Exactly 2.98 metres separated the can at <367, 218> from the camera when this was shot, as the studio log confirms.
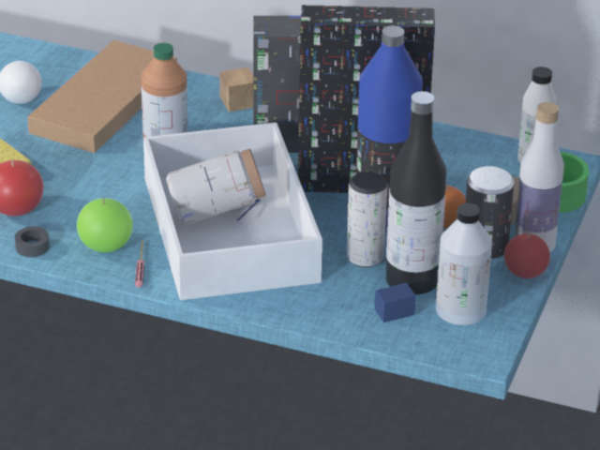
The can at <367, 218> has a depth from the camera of 2.98 metres.
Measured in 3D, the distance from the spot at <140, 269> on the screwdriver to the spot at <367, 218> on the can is 0.33 metres.
